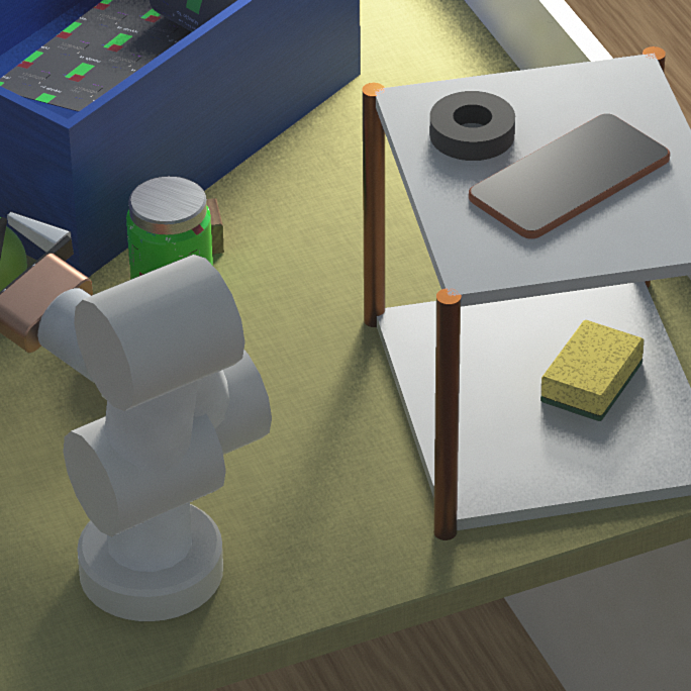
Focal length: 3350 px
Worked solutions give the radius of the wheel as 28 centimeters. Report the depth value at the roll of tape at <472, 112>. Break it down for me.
Physical span ≈ 6.8 cm
Opposite edges: (429, 125), (514, 125)
Span in the image = 514 - 429 = 85 px
Depth = focal length × physical span / span in the image = 3350 × 6.8 / 85 = 268.0 cm
